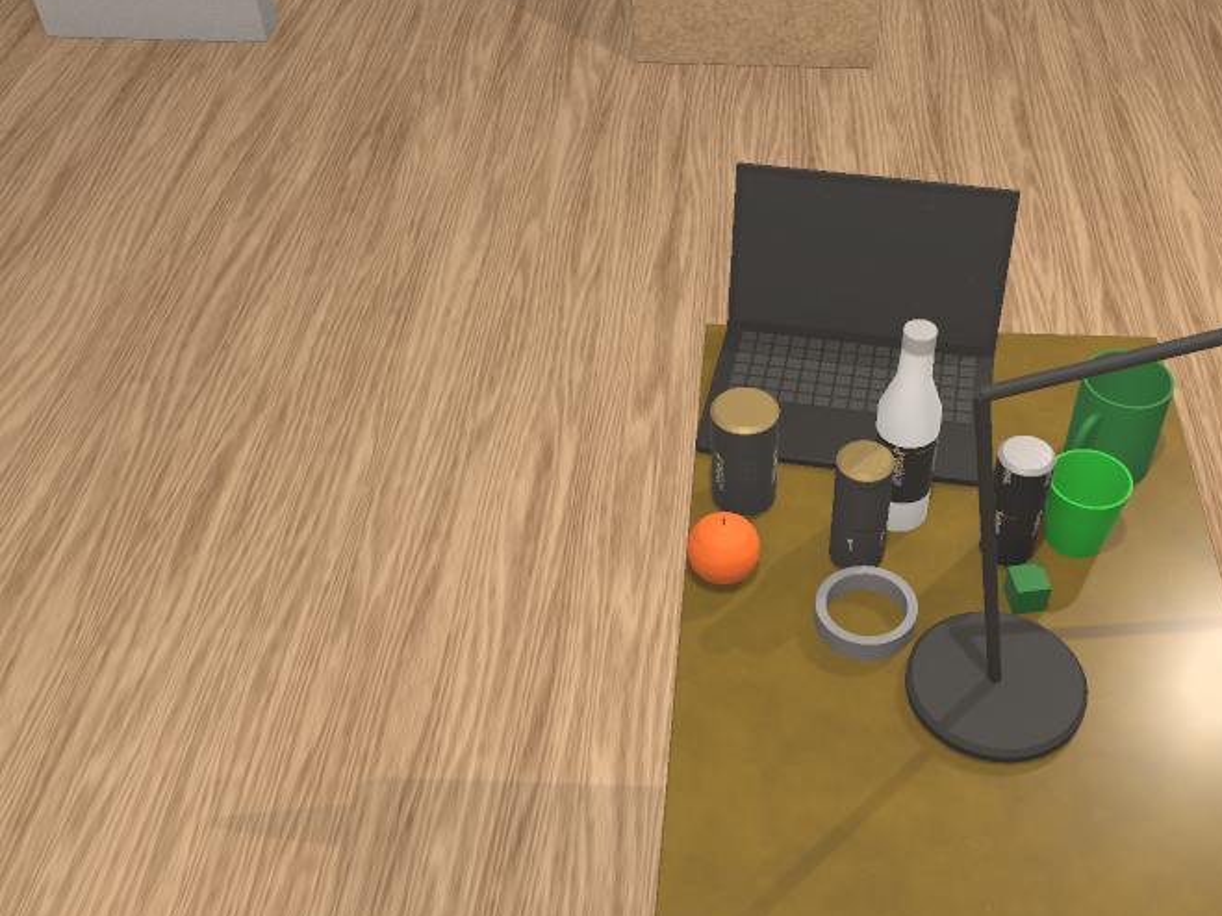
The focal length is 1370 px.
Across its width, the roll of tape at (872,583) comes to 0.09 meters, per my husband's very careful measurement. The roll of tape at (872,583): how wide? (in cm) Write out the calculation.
Physical size = 9.0 cm (as stated)
There's nothing to calculate: the width is 9.0 cm.
